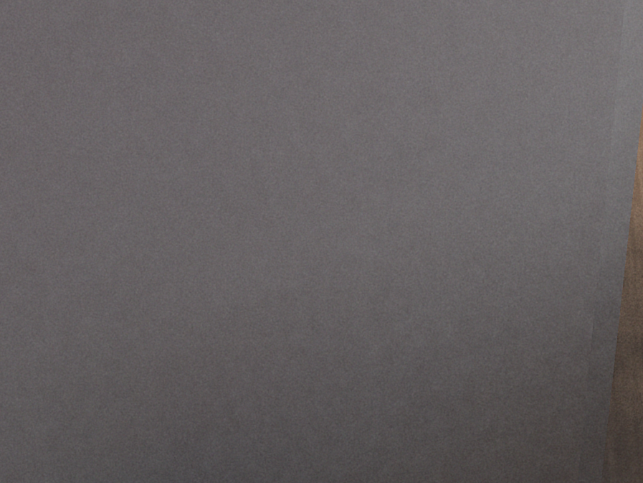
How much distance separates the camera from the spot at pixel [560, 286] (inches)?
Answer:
23.3 inches
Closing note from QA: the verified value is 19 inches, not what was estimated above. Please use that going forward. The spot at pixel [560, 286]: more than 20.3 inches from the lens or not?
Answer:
no
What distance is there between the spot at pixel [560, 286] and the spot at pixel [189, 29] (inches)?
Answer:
5.1 inches
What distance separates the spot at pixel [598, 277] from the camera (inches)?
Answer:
19.6 inches
